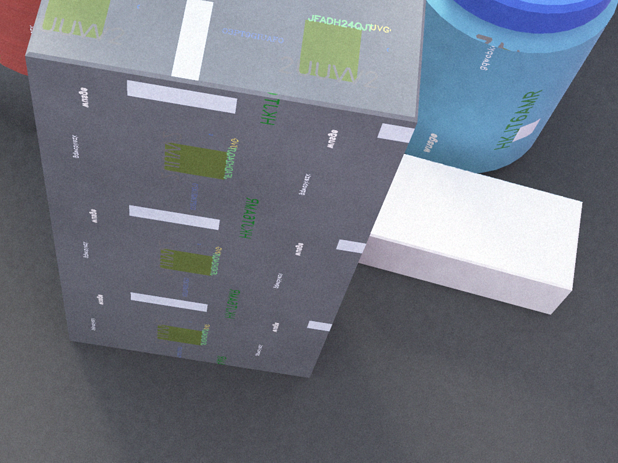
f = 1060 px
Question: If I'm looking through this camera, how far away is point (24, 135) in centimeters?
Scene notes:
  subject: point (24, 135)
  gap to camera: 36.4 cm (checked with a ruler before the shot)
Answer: 36.4

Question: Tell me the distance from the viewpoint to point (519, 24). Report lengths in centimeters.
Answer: 30.8

